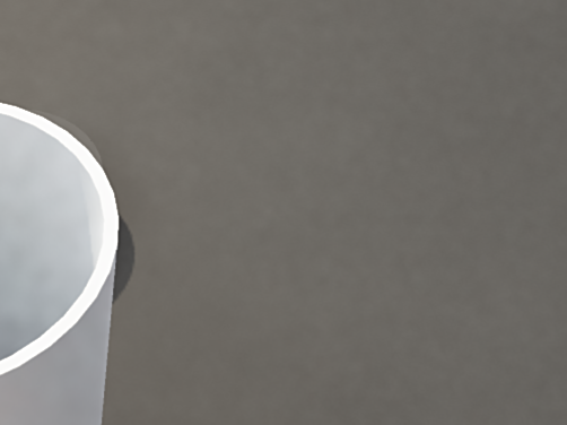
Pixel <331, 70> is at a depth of 526 millimetres.
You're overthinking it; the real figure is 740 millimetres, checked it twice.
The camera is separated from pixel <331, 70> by 740 millimetres.
